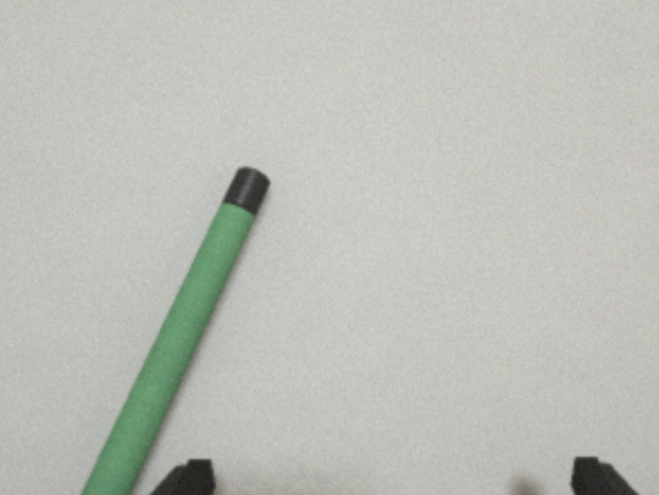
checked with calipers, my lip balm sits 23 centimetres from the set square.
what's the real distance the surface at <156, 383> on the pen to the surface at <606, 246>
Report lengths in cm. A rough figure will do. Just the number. 15
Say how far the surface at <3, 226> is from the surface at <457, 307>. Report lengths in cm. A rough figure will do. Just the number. 13
